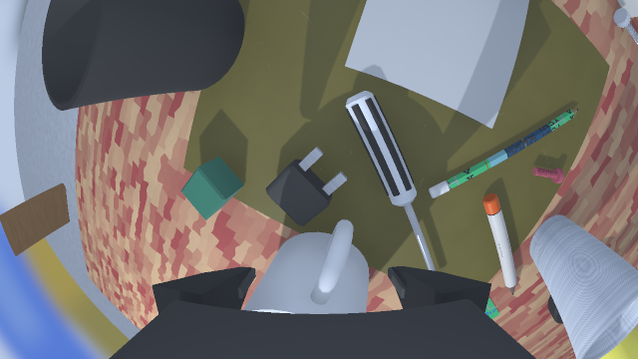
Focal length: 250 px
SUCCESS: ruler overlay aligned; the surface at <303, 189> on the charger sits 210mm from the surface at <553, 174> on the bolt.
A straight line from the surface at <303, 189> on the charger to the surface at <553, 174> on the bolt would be 210mm long.
